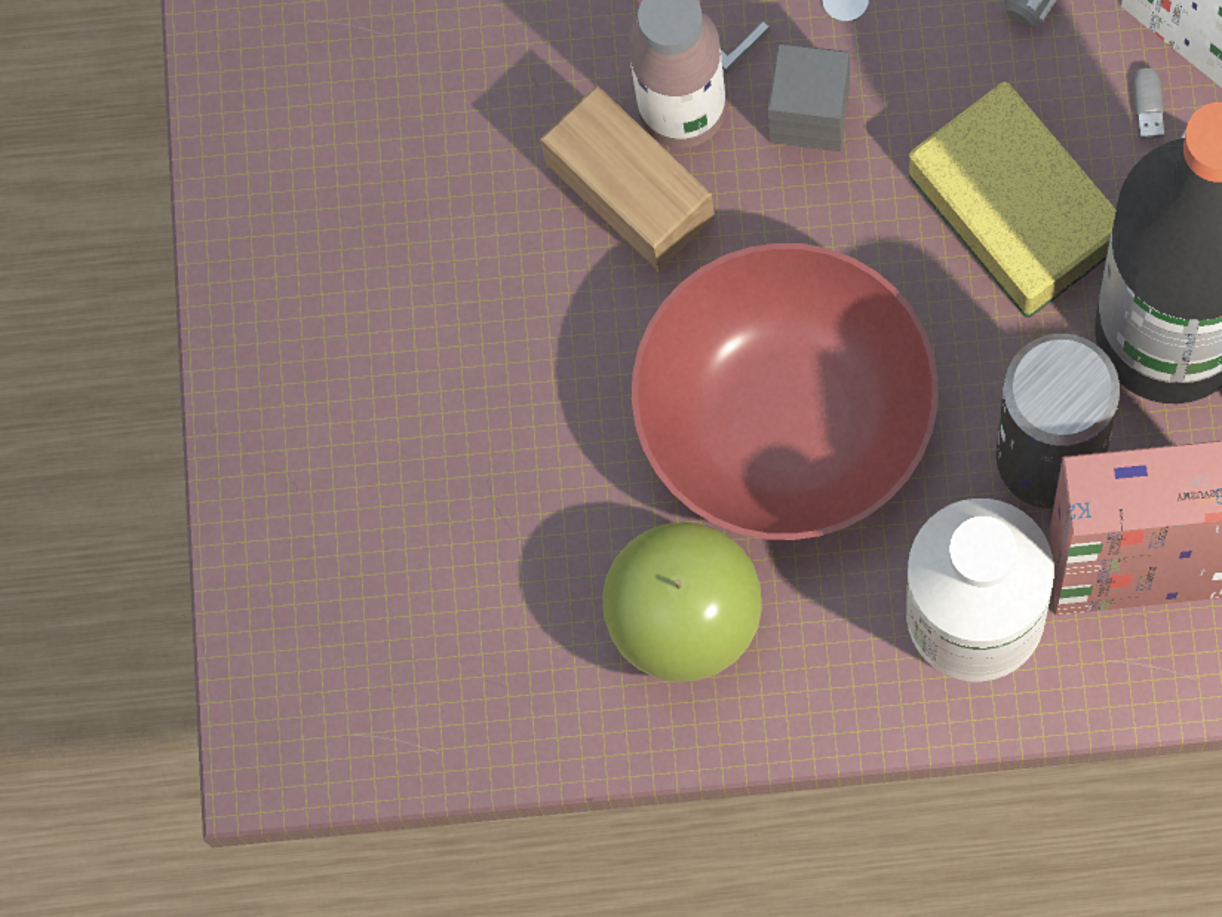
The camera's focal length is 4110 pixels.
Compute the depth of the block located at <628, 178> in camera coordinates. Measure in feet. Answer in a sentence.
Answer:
The camera depth at the block located at <628, 178> is 6.6 ft.
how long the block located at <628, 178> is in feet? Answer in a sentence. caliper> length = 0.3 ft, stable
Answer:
Along its longest axis, the block located at <628, 178> measures 0.3 ft.
